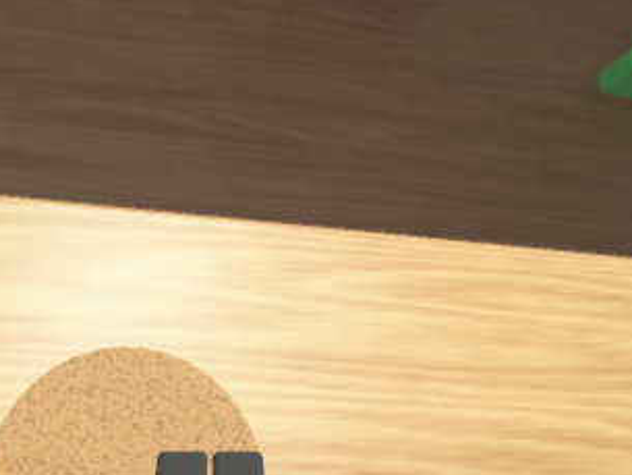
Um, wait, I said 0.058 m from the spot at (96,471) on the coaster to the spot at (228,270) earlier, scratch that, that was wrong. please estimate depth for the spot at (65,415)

That's 0.252 m.

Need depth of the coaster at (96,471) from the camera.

0.249 m.

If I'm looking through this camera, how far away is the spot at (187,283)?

0.291 m, roughly.

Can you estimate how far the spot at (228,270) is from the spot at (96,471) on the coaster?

approx 0.088 m

